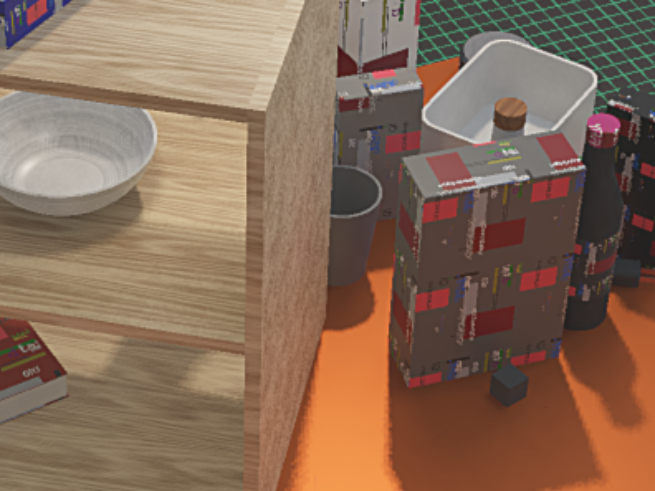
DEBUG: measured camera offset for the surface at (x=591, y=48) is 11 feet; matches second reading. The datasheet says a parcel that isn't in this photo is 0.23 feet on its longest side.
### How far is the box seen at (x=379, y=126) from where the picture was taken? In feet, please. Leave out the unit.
5.9

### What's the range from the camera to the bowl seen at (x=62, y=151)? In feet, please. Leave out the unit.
5.2

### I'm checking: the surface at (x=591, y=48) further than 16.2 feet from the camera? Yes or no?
no

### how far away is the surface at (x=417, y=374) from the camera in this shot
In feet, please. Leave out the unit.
5.6

